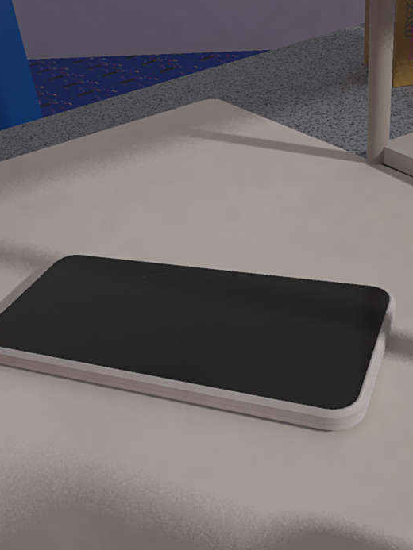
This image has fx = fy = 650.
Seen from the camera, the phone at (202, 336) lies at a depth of 22.6 cm.
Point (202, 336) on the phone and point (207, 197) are 13.3 cm apart.
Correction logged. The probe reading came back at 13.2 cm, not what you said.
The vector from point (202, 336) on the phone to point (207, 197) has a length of 13.2 cm.
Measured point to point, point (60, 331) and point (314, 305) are 9.3 cm apart.
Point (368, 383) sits 19.7 cm from the camera.
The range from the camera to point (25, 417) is 21.2 cm.
